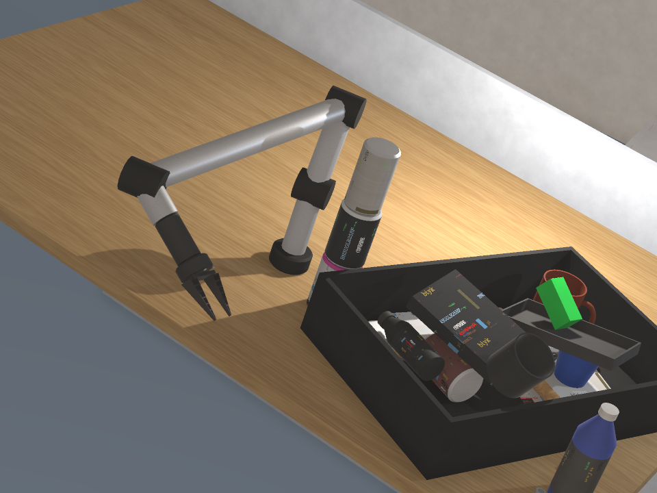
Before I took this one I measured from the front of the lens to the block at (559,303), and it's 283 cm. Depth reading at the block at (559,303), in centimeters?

283 cm

